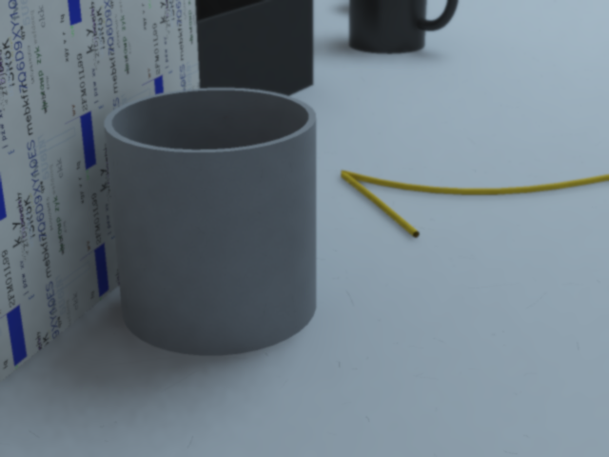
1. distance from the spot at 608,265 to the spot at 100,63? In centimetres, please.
25.3
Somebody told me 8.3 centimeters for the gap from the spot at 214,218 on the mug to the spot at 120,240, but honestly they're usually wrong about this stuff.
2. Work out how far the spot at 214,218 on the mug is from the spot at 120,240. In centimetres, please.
5
